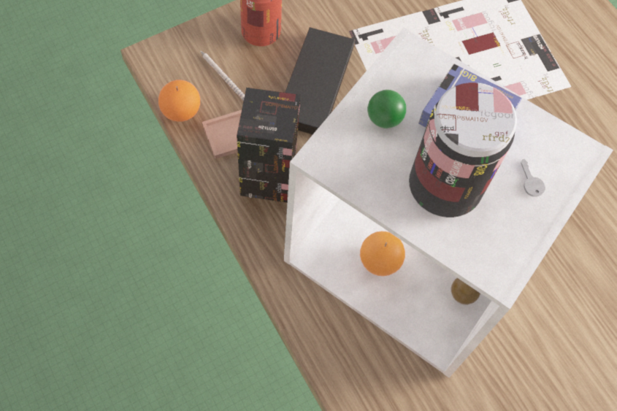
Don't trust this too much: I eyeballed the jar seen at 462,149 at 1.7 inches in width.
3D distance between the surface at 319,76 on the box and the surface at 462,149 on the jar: 22.1 inches.
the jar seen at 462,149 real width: 3 inches.
